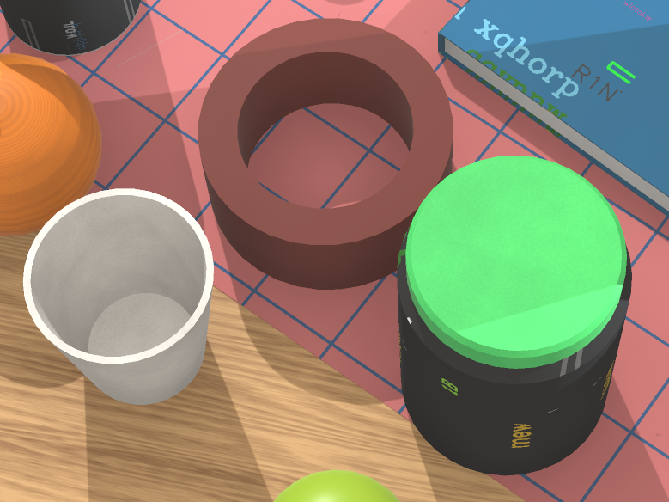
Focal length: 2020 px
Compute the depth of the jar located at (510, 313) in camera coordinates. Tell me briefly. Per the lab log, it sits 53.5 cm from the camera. 53.5 cm from the camera.
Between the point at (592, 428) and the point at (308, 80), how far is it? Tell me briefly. 14.6 cm
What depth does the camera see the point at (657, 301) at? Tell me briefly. Depth: 64.1 cm.
